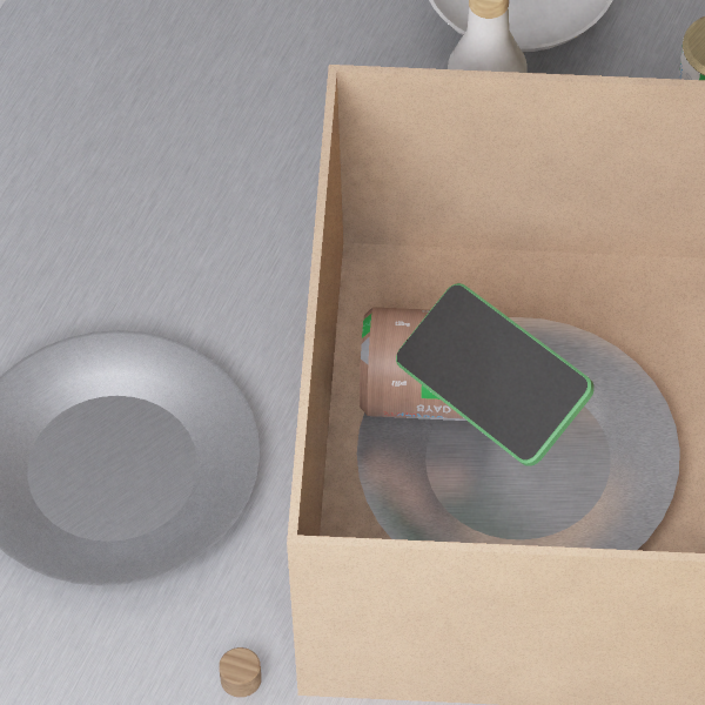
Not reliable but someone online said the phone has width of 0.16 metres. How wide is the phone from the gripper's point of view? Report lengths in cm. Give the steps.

Distance ≈ 237.5 cm
Endpoints: (462, 415), (527, 332)
Size in the image = √((527 − 462)² + (415 − 332)²) = 105 px
Focal length ≈ 3330 px
Physical size = distance × size in the image / focal length = 237.5 × 105 / 3330 = 7.5 cm
